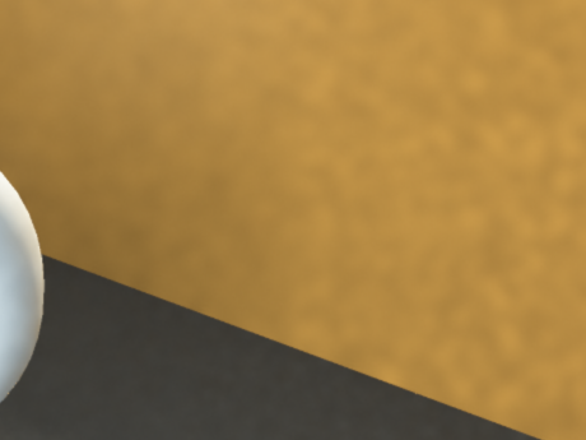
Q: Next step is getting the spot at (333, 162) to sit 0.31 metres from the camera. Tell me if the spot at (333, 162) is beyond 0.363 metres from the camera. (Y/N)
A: Y
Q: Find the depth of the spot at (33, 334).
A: 0.461 metres from the camera.
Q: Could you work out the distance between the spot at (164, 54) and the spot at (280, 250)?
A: 0.049 metres
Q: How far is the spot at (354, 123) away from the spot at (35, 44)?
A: I'd say 0.072 metres.
